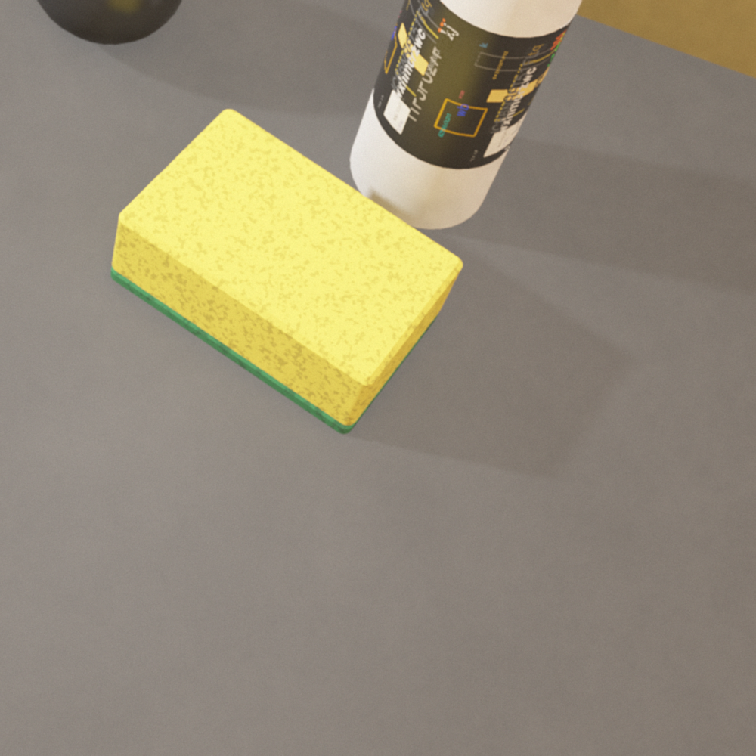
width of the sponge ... 80 mm
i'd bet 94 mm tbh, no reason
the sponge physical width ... 80 mm
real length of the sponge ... 115 mm
